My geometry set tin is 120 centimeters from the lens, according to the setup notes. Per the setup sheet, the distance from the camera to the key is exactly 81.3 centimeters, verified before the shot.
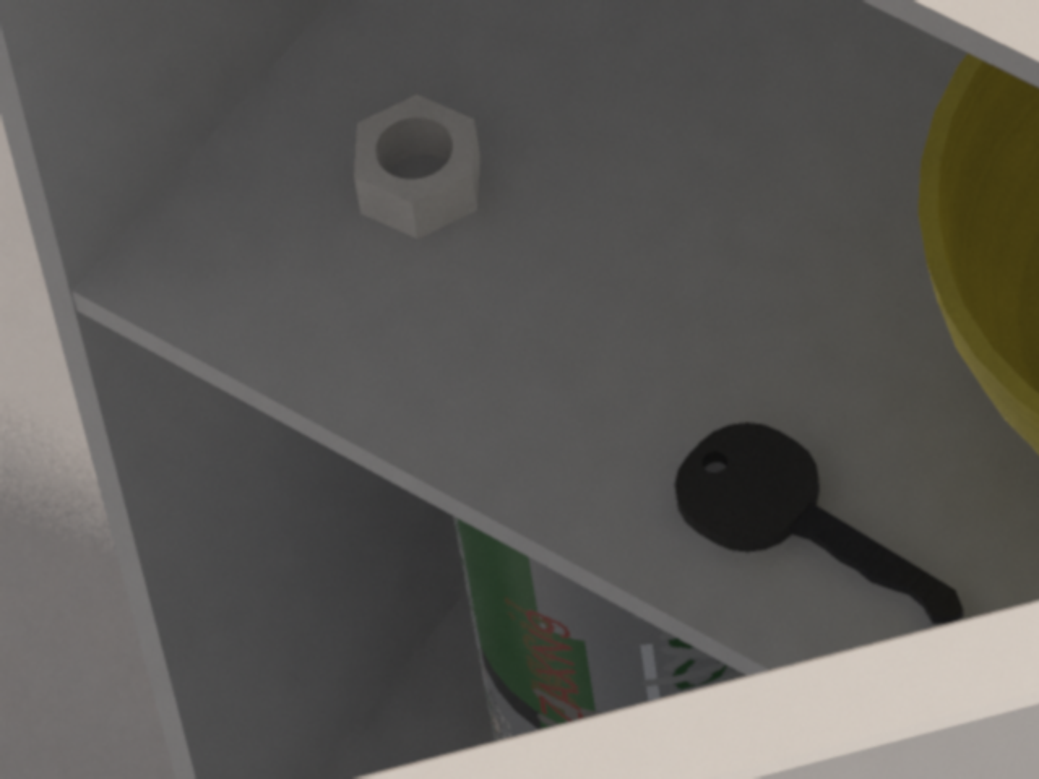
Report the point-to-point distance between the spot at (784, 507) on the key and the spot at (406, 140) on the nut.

~8.1 centimeters

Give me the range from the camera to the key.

81.3 centimeters

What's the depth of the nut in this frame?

~85.1 centimeters

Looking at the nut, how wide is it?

~1.7 centimeters

